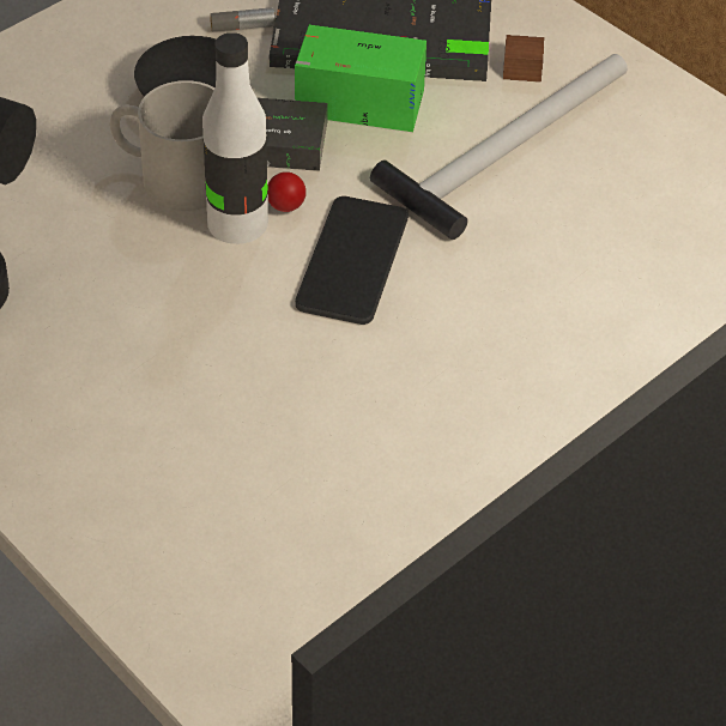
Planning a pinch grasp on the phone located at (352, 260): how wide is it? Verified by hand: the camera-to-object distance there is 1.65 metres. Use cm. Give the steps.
Depth ≈ 165.0 cm (as stated)
Endpoints: (316, 247), (388, 272)
Span in the image = √((388 - 316)² + (272 - 247)²) = 76 px
Focal length ≈ 2000 px
True span = depth · span in the image / focal length = 165.0 · 76 / 2000 = 6.3 cm
